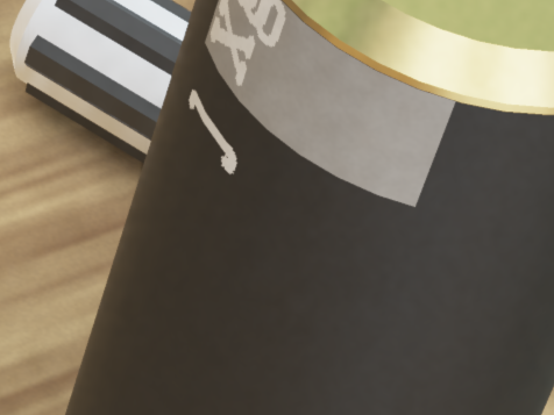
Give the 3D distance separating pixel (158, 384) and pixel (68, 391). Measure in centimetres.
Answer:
~9.9 cm
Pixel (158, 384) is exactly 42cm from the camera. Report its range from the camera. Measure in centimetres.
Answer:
42 cm
